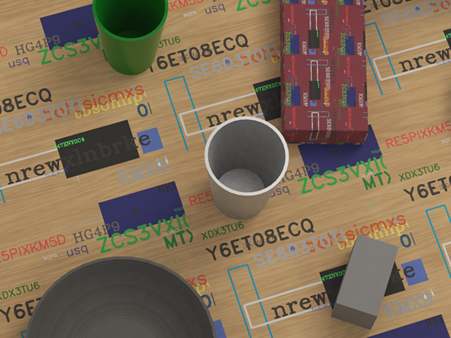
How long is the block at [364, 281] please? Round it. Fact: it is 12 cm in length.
12 cm

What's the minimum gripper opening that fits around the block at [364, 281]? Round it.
6 cm

